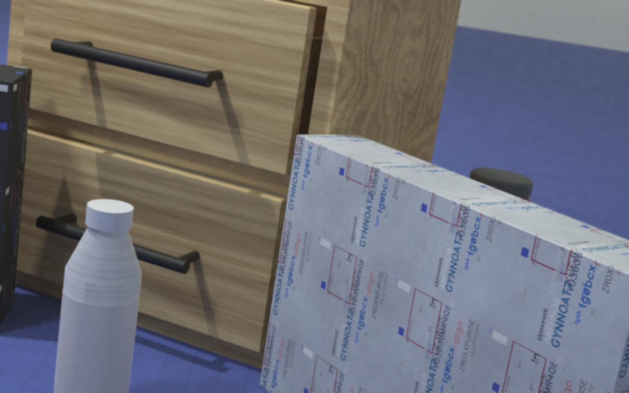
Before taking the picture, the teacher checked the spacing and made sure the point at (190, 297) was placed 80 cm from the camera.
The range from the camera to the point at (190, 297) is 80 cm.
